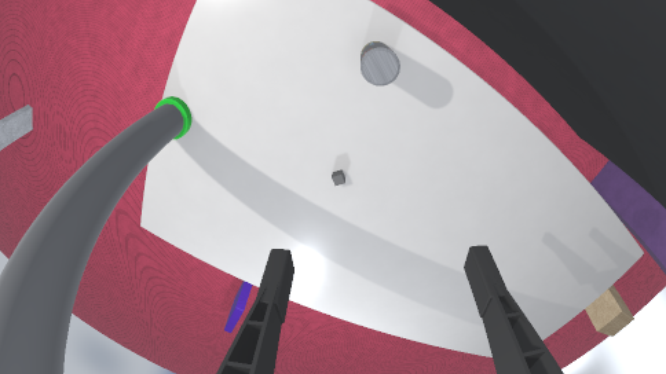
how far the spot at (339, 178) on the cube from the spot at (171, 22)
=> 1220mm
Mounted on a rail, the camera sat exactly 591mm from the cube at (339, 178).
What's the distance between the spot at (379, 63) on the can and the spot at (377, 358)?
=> 2783mm
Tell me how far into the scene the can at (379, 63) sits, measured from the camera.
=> 366mm
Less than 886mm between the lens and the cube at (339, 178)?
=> yes
